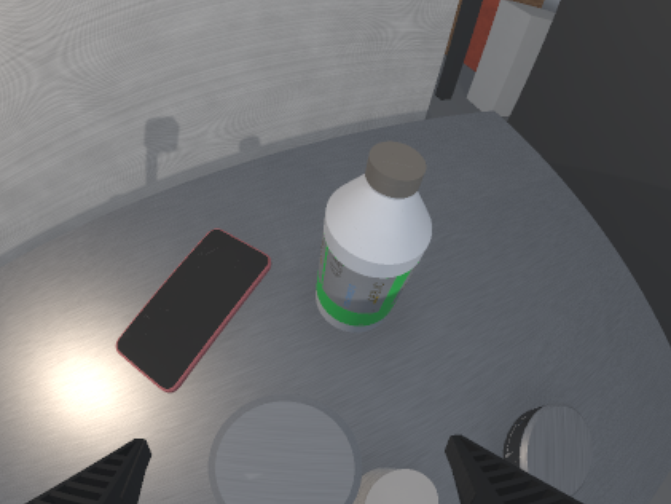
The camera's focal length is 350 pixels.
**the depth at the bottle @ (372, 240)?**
192 mm

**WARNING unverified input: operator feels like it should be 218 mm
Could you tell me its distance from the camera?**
192 mm

